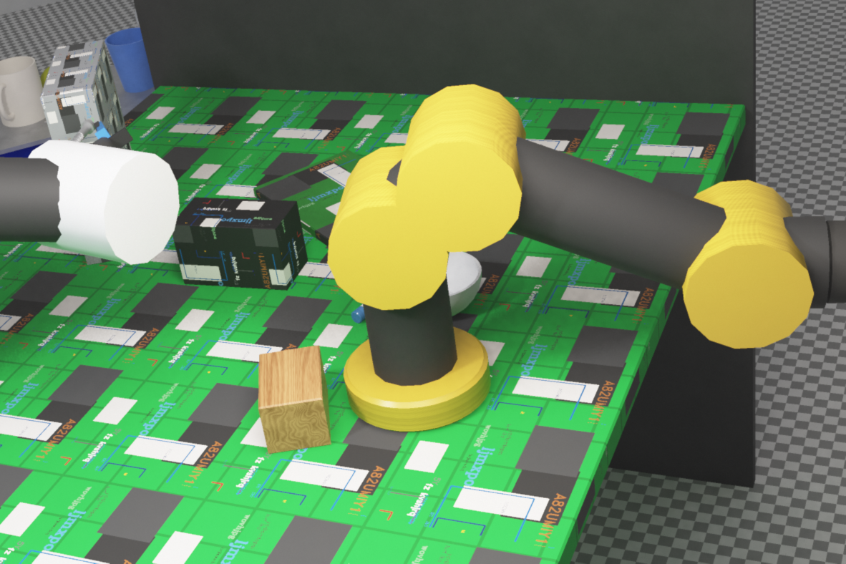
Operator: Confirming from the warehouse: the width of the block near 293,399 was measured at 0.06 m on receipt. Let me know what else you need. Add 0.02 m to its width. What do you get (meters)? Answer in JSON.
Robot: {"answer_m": 0.08}
